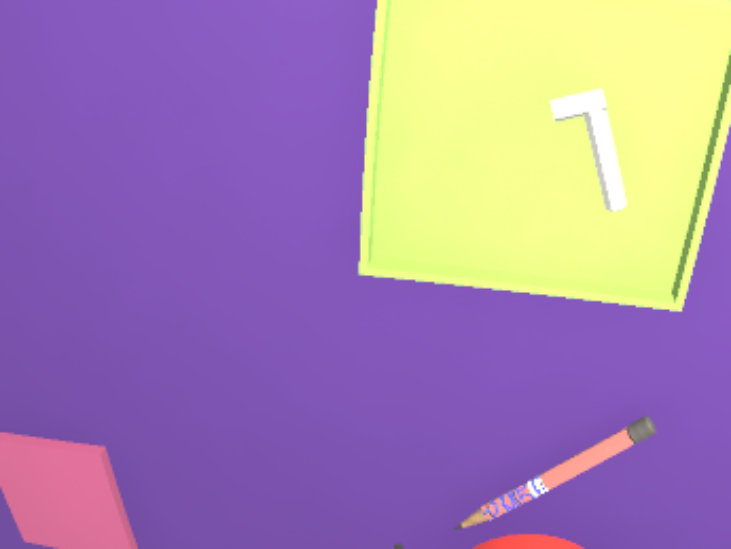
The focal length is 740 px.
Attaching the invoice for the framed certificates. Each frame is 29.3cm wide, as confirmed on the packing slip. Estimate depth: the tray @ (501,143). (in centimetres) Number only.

27.2

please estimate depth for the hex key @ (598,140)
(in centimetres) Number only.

25.7

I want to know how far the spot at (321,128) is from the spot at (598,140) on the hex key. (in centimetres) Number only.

10.5

